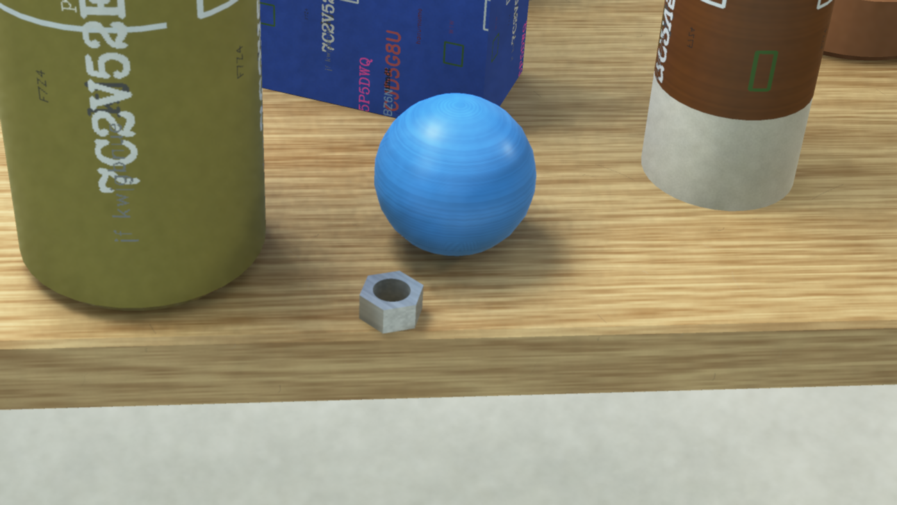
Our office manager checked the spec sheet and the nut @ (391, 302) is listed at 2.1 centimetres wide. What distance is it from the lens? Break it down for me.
Real span: about 2.1 cm (given)
Endpoints: (359, 301), (422, 303)
Span in the image = sqrt((422 - 359)^2 + (303 - 301)^2) = 63 px
Focal length: about 1480 px
Distance = focal length * real span / span in the image = 1480 * 2.1 / 63 = 49.3 cm
